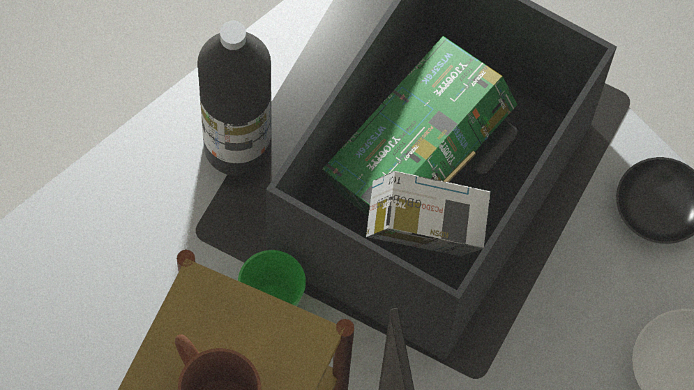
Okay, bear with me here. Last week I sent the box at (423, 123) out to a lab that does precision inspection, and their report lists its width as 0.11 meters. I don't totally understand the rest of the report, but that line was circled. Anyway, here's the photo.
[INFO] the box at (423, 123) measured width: 0.11 meters
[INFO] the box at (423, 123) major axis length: 0.21 meters
